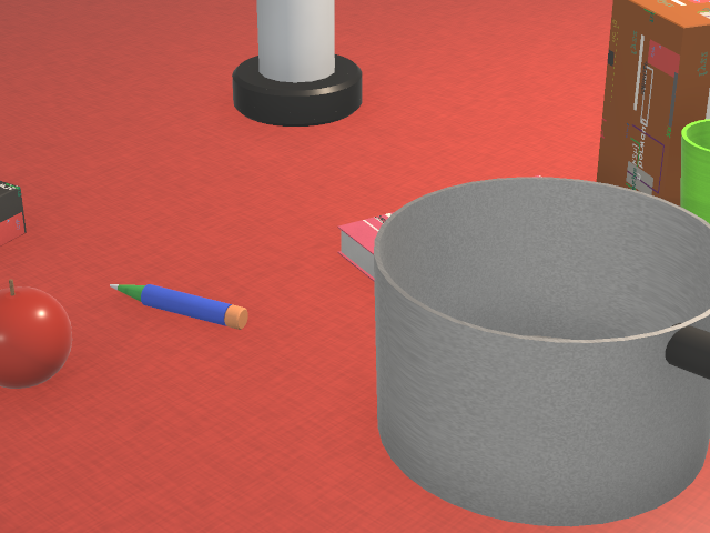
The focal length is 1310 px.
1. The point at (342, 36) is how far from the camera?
around 56.6in
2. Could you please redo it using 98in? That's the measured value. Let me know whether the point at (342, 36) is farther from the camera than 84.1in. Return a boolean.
true
